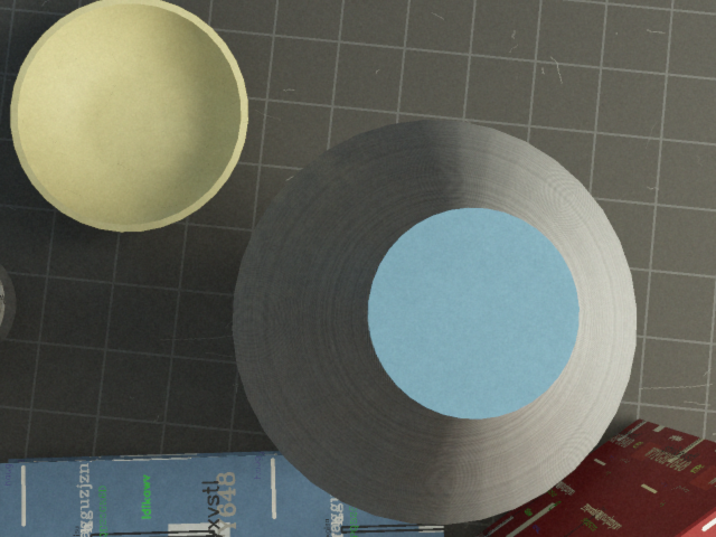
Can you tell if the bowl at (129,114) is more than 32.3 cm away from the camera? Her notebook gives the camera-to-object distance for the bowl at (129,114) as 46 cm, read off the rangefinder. Yes
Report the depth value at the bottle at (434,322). Approx. 14.7 cm
